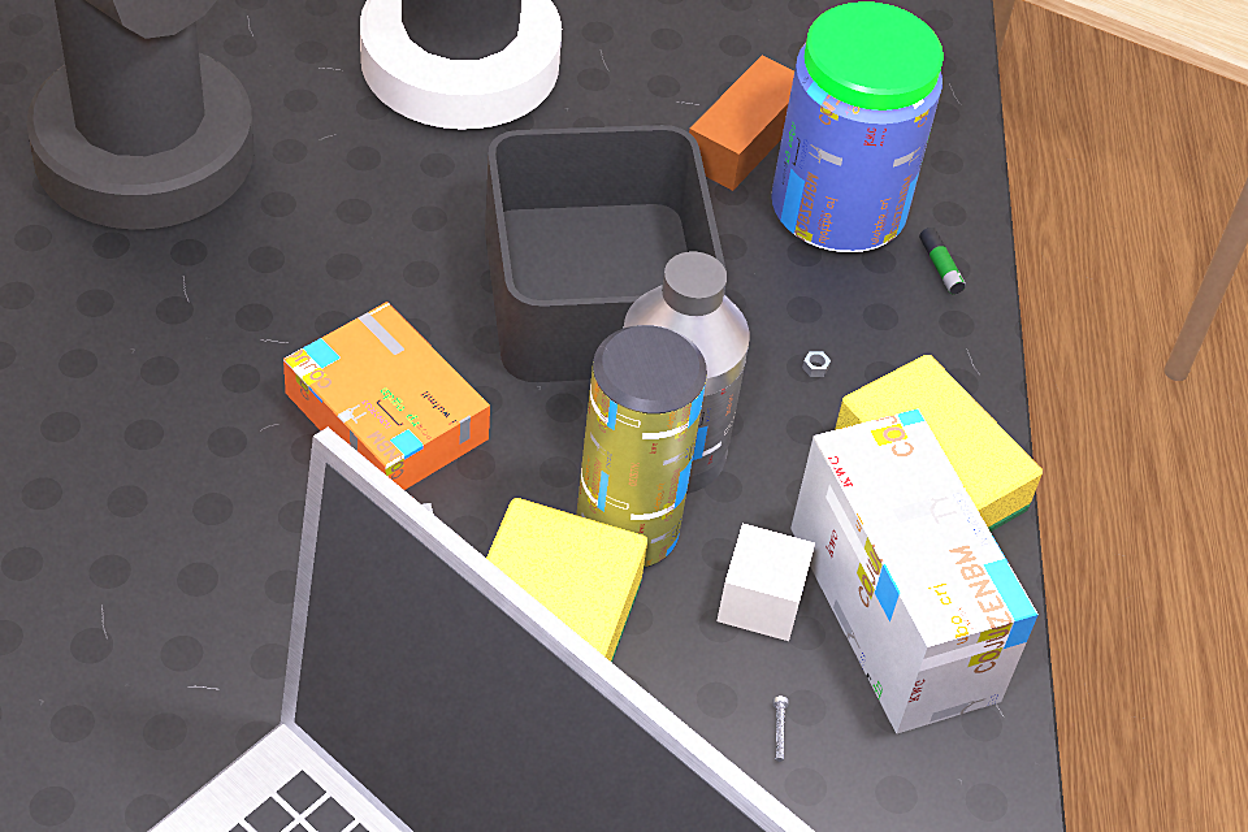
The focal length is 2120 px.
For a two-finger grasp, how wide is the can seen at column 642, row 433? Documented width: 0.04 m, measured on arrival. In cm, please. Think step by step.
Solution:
Real size ≈ 4.0 cm (as stated)
No estimate is needed, so the answer is 4.0 cm.
